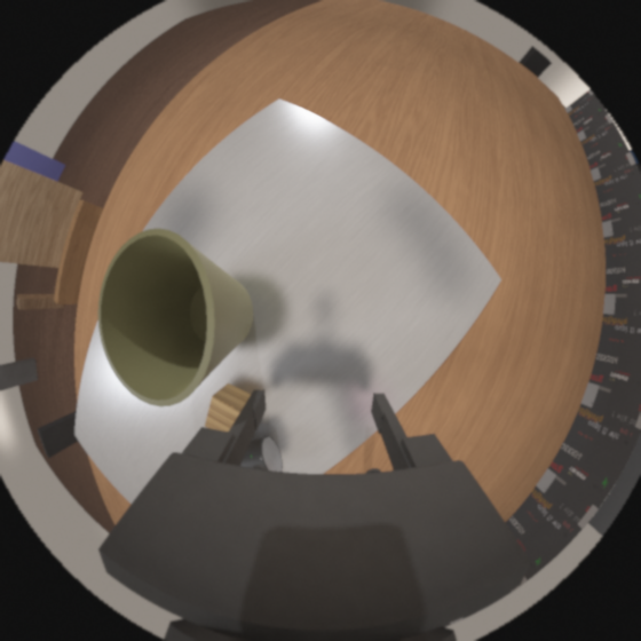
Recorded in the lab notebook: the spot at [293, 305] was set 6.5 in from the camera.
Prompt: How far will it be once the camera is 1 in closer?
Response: 5.5 in

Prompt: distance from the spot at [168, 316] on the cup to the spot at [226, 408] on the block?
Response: 3.2 in

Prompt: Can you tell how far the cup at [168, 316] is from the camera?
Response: 5.4 in

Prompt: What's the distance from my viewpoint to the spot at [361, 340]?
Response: 6.5 in

